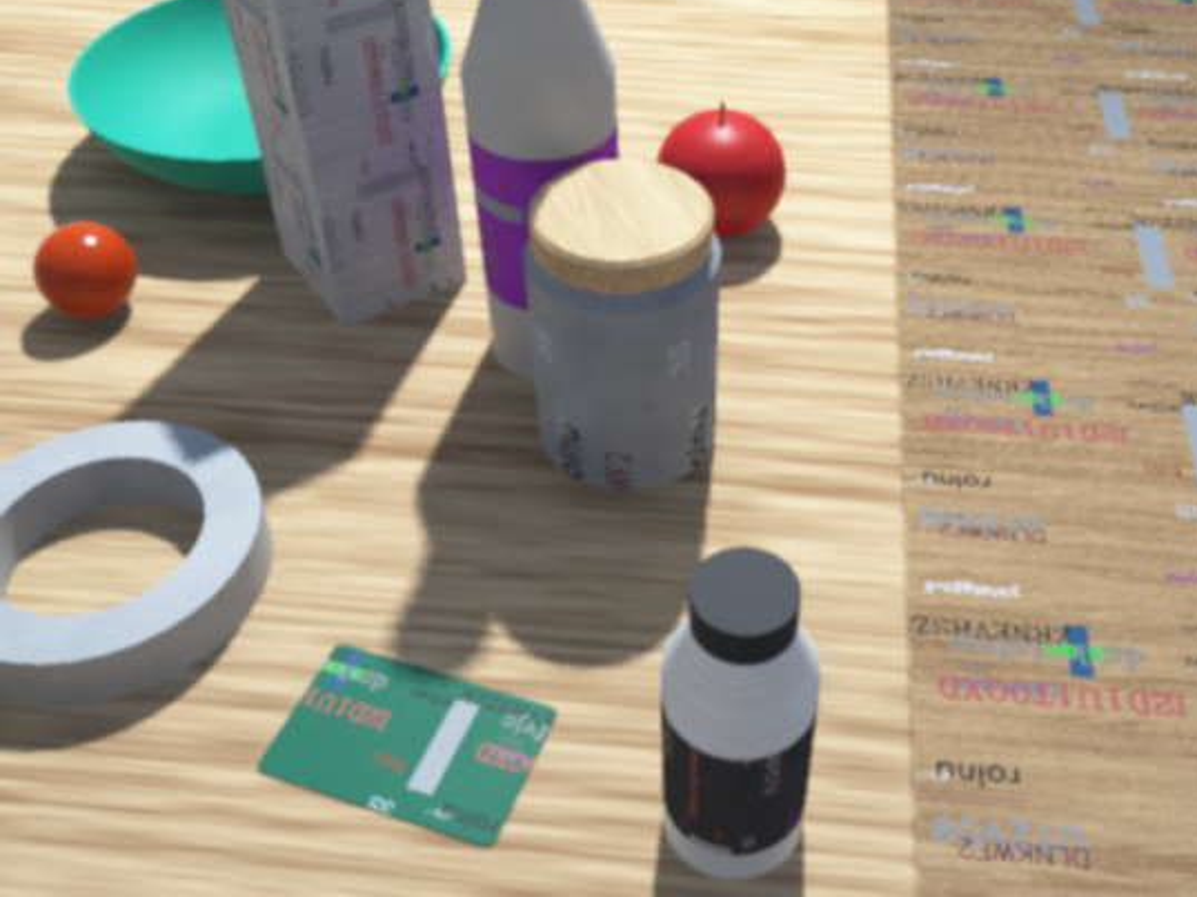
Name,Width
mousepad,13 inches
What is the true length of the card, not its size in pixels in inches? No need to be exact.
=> 3
